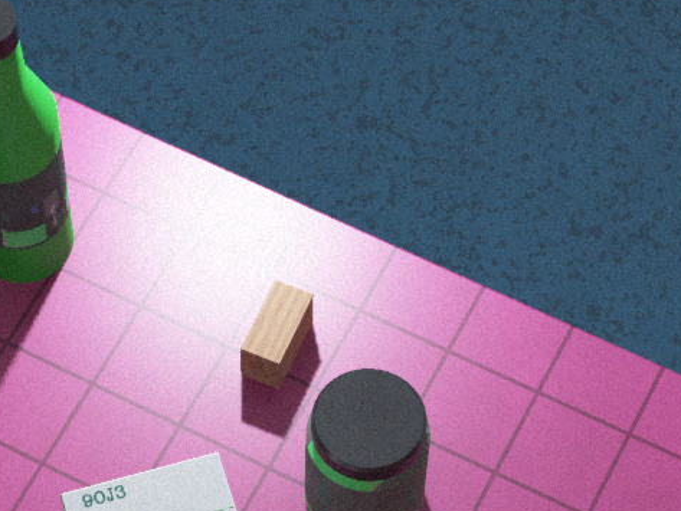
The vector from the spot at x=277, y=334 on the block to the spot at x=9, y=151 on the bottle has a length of 0.2 meters.
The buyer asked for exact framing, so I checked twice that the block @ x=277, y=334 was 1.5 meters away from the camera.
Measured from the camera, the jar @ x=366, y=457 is 1.4 meters away.
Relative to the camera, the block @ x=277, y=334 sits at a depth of 1.5 meters.
